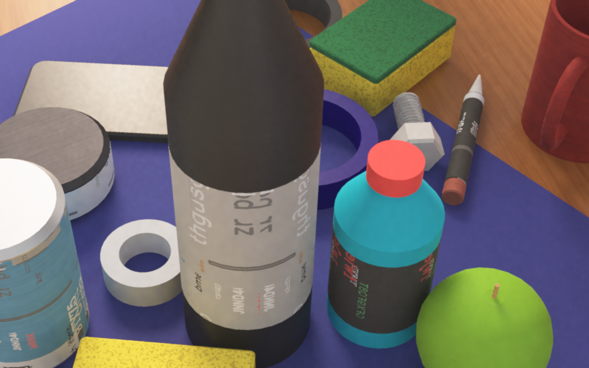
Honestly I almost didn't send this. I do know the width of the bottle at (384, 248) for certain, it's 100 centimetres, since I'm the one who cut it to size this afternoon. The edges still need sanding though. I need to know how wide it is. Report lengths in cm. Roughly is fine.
That 100 centimetres doesn't fit this picture. I'd estimate 6 centimetres.
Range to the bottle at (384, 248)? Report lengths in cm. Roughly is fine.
52 centimetres
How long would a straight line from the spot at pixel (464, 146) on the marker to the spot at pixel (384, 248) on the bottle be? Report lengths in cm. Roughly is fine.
19 centimetres
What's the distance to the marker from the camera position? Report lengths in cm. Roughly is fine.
69 centimetres
